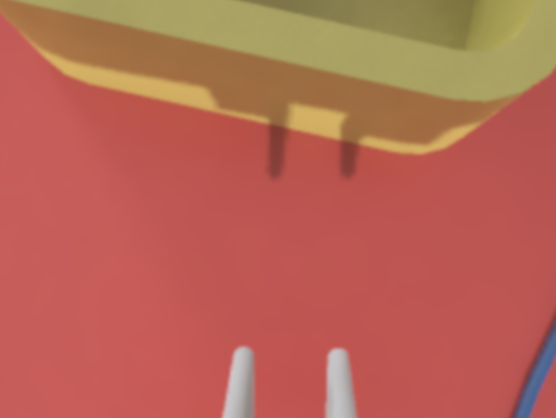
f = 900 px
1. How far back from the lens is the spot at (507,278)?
About 7.8 inches.
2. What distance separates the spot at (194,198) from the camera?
About 7.8 inches.
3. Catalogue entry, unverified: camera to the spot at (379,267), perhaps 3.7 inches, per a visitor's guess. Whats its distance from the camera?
About 7.8 inches.
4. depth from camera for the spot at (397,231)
About 7.8 inches.
